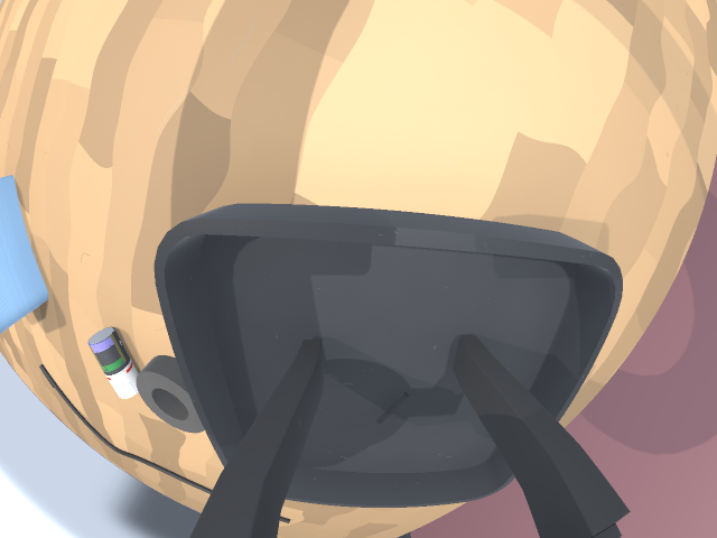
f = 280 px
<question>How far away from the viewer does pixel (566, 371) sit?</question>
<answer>12.7 cm</answer>
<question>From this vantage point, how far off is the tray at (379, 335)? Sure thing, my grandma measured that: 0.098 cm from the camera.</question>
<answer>I think there's been a mix-up: it looks like 14.1 cm, not 0.098 cm.</answer>
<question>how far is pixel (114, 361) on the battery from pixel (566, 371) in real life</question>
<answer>29.4 cm</answer>
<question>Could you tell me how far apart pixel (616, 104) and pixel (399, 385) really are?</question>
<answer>20.8 cm</answer>
